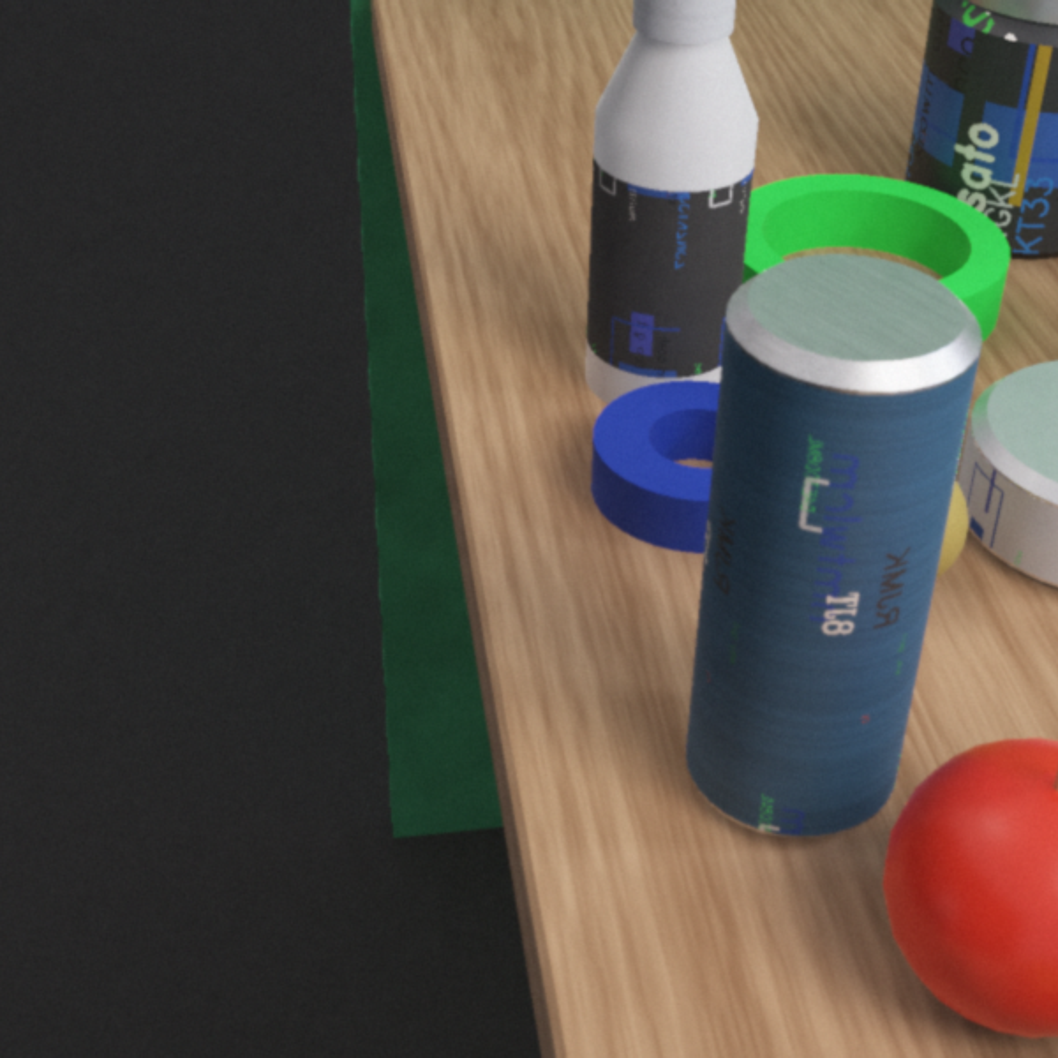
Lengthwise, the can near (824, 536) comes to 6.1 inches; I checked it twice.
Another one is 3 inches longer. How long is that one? 9.1 inches
